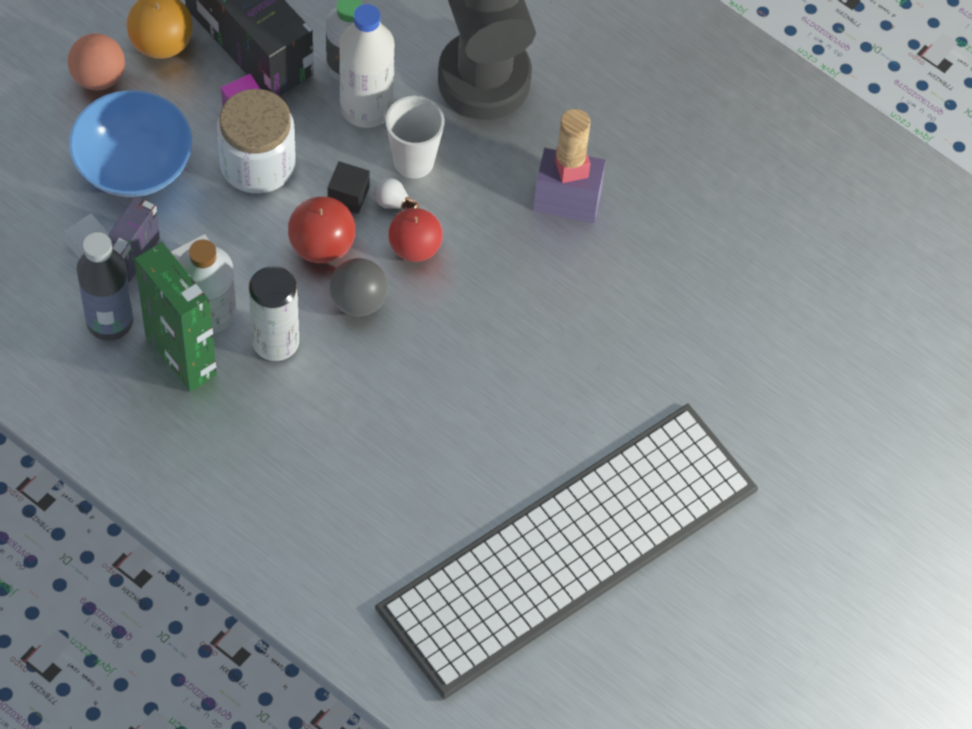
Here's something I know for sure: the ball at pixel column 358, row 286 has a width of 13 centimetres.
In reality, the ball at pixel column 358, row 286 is 13 centimetres wide.
